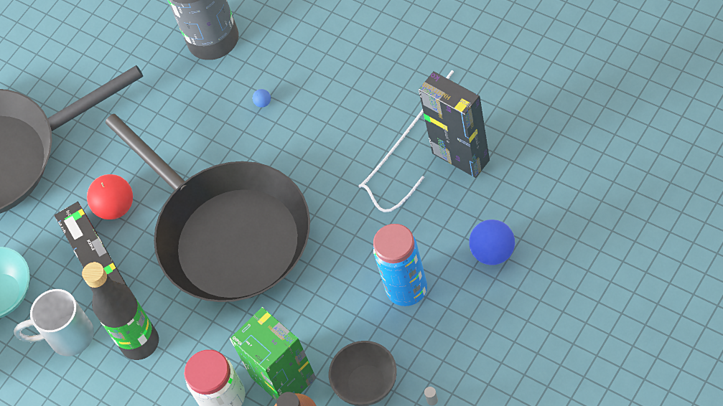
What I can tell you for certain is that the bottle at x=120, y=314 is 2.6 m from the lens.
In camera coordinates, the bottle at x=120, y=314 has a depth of 2.6 m.
